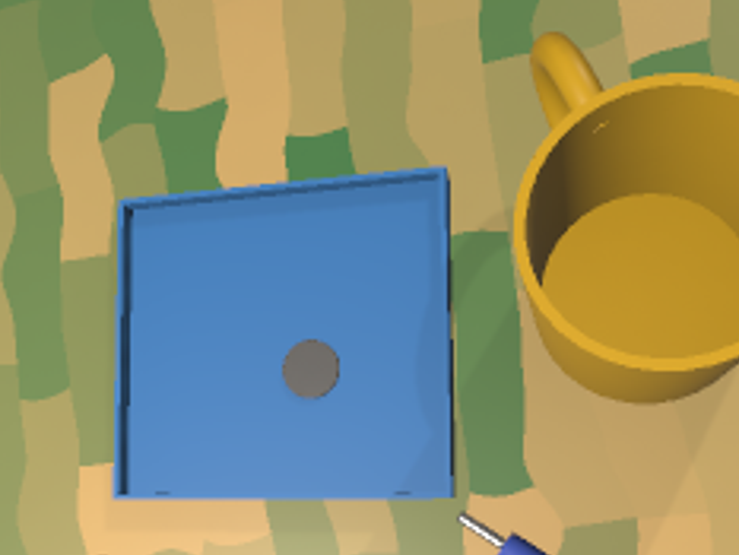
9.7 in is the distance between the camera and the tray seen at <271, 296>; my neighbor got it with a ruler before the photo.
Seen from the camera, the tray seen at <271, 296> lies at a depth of 9.7 in.
